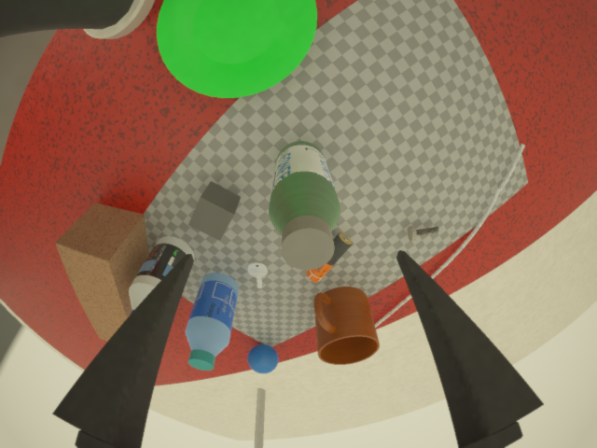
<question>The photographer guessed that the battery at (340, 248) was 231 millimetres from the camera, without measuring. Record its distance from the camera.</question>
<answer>294 millimetres</answer>
